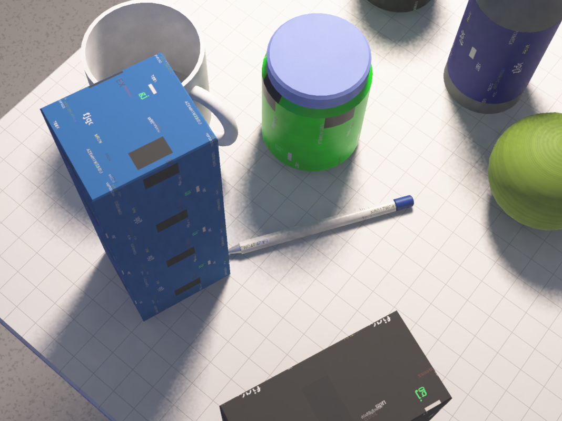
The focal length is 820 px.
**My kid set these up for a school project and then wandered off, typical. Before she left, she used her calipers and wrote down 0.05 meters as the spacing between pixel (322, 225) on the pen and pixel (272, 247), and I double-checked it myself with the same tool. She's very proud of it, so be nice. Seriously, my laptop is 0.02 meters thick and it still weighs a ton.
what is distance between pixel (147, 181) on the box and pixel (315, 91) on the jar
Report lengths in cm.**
I get 20.8 centimetres.

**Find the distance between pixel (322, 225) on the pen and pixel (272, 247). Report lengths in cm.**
I get 5 centimetres.

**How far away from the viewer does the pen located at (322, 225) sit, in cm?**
74.1 centimetres.

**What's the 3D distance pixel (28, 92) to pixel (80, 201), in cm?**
It comes to 138.2 centimetres.

